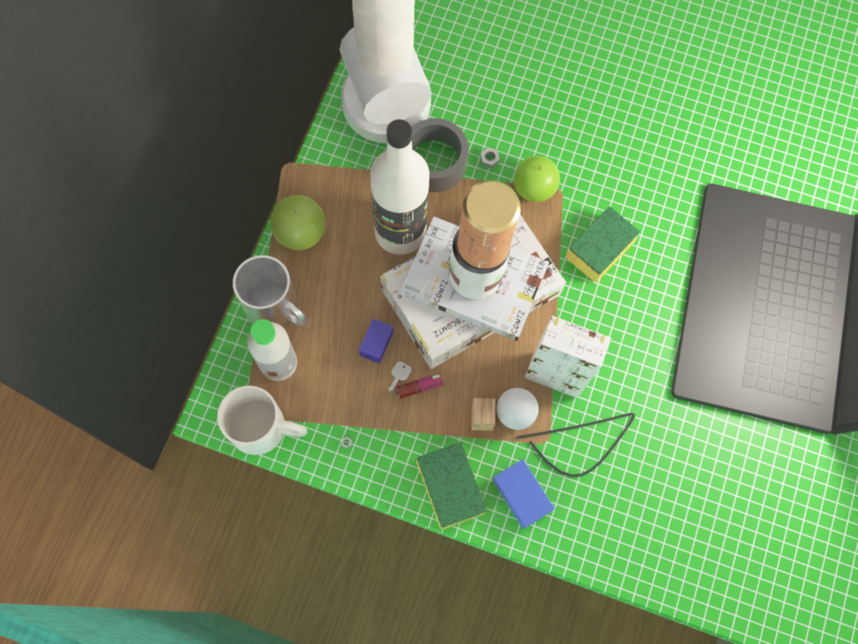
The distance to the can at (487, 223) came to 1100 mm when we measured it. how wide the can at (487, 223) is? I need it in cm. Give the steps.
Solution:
Depth: about 110.0 cm (as stated)
Opposite edges: (461, 217), (514, 231)
Size in pixels = sqrt((514 - 461)^2 + (231 - 217)^2) = 55 px
Focal length: about 950 px
Actual size = depth * size in pixels / focal length = 110.0 * 55 / 950 = 6.4 cm
